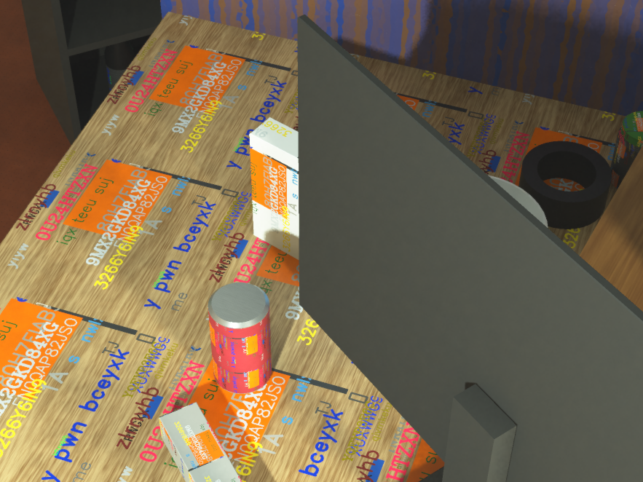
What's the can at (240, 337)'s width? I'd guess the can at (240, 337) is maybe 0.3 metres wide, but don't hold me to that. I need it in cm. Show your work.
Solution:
Depth ≈ 143.5 cm
Endpoints: (210, 339), (270, 336)
Apparent size = √((270 - 210)² + (339 - 336)²) = 60 px
Focal length ≈ 1320 px
Real size = depth × apparent size / focal length = 143.5 × 60 / 1320 = 6.5 cm
